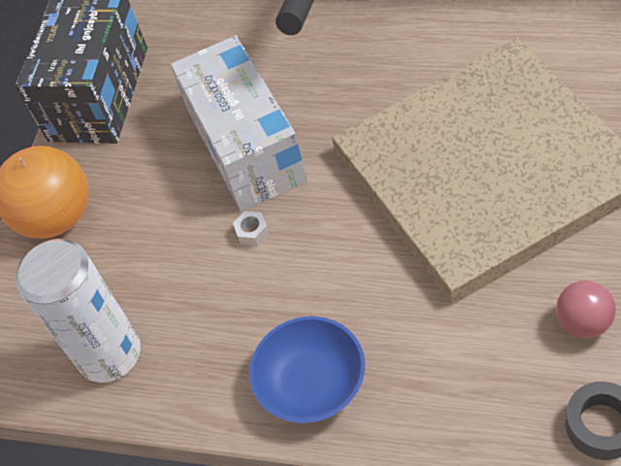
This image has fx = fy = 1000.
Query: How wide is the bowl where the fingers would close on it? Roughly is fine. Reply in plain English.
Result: Close to 9 centimetres.
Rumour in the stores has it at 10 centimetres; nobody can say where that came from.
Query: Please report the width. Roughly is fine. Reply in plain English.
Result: I'd put it at 9 centimetres.
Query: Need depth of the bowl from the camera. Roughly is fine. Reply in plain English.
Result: 77 centimetres from the camera.
